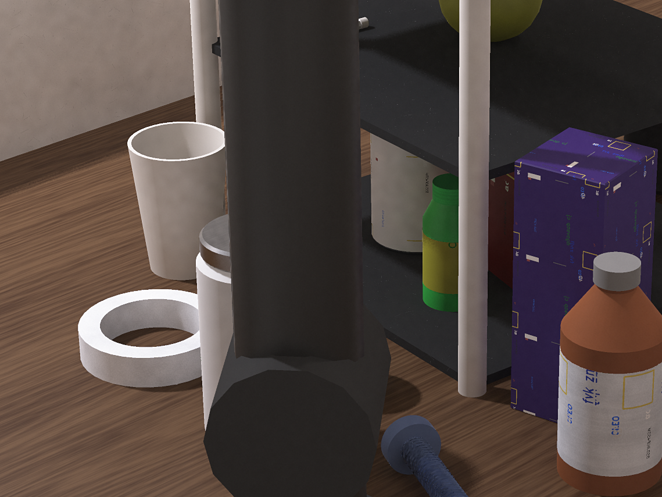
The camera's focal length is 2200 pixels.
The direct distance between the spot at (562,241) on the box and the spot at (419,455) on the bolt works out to 0.17m.
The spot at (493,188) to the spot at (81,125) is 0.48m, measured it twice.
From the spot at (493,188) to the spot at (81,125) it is 0.48m.
